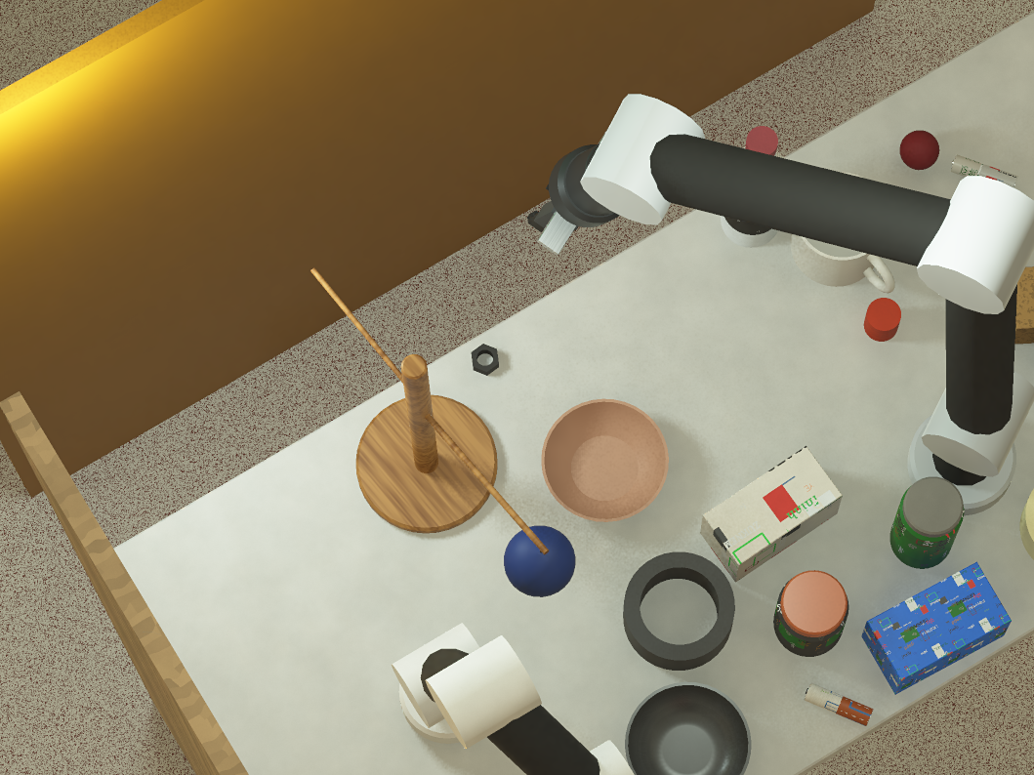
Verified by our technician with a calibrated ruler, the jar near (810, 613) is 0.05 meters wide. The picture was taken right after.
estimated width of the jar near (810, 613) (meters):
0.05
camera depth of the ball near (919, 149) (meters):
2.87
